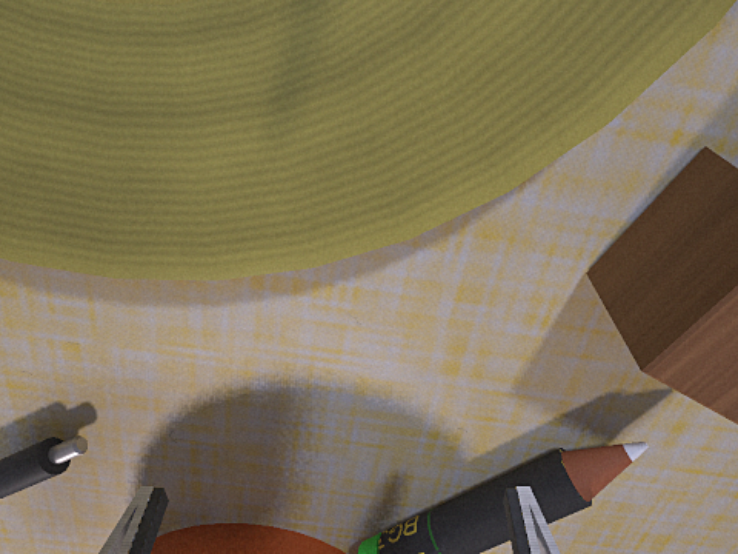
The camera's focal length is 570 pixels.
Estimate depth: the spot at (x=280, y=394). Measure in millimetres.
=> 163
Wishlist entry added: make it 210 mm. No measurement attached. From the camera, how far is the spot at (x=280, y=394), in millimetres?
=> 163
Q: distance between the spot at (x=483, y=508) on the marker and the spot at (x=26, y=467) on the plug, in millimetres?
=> 134
